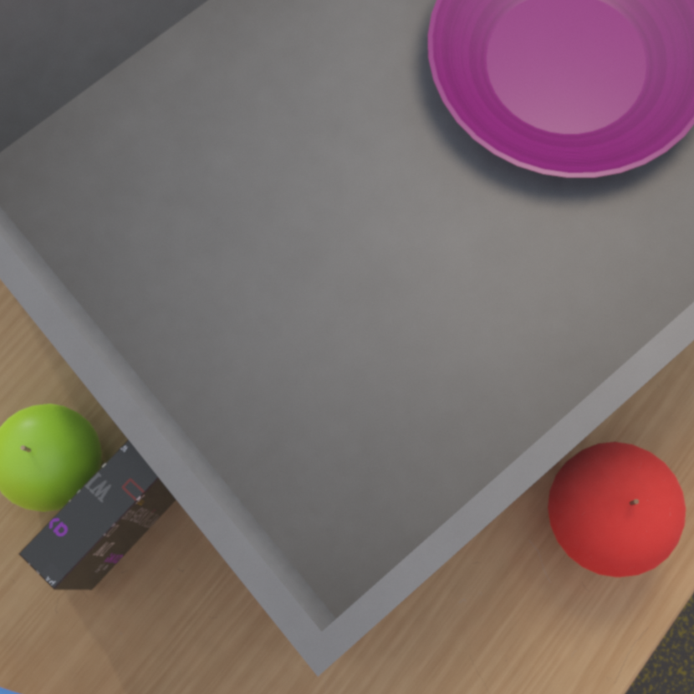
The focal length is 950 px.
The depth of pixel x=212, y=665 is 56 cm.
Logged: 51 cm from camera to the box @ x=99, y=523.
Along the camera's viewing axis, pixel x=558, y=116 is 63 cm out.
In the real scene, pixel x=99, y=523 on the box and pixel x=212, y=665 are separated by 12 cm, point to point.
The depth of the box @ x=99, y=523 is 51 cm.
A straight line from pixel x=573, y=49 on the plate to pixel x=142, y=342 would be 35 cm long.
